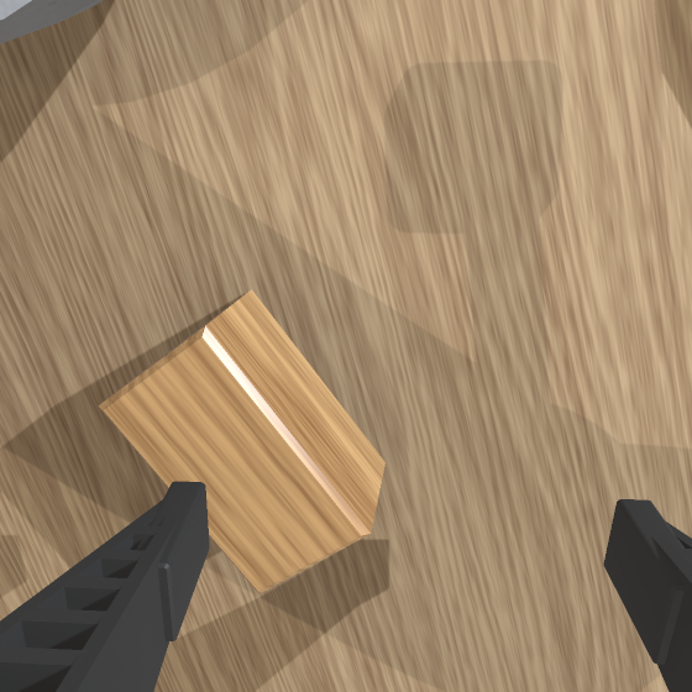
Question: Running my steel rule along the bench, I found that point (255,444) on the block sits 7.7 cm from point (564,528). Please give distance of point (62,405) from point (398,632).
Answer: Approx. 10.3 cm

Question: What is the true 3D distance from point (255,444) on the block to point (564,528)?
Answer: 7.7 cm

